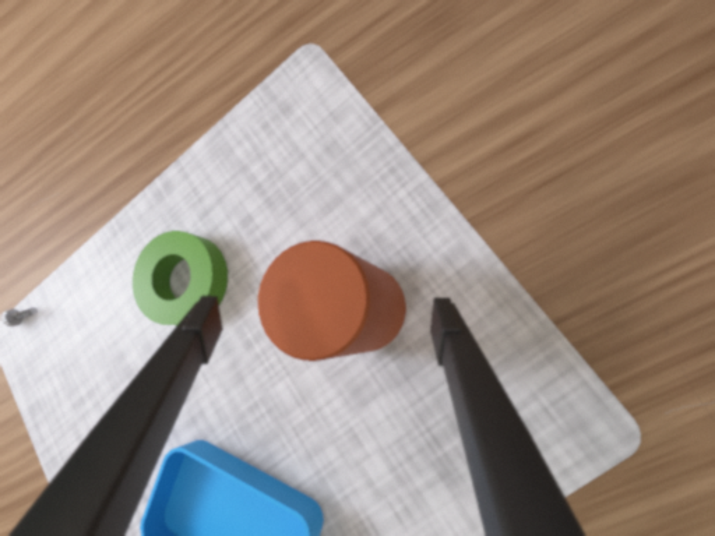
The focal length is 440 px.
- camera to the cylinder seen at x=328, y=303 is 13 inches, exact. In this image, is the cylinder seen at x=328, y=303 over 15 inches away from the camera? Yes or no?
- No
